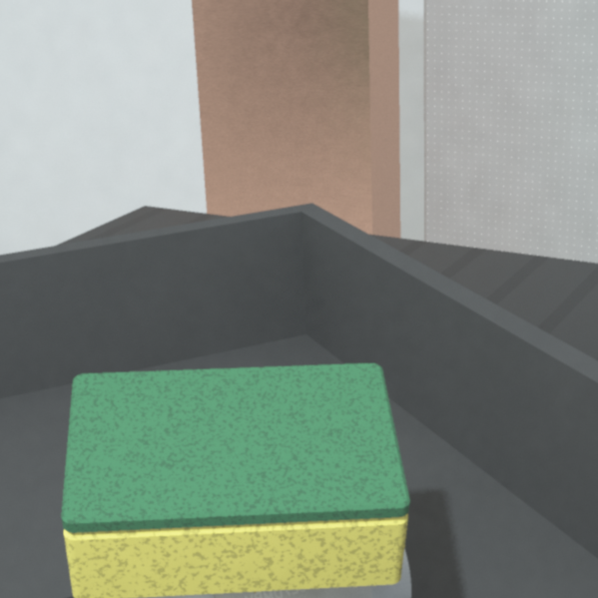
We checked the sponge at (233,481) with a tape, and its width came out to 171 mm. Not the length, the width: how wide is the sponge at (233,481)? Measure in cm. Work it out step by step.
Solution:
True size ≈ 17.1 cm (from the question)
No estimate is needed, so the answer is 17.1 cm.
